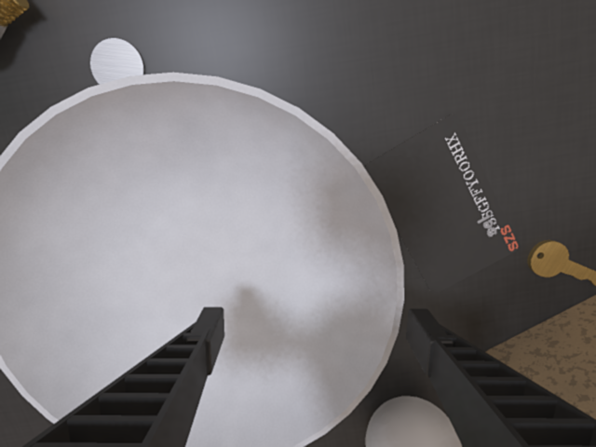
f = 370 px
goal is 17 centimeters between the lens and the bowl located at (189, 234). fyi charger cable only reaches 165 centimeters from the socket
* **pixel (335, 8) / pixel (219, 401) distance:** 21 centimeters
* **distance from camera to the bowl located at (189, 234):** 20 centimeters
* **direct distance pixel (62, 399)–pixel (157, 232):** 9 centimeters
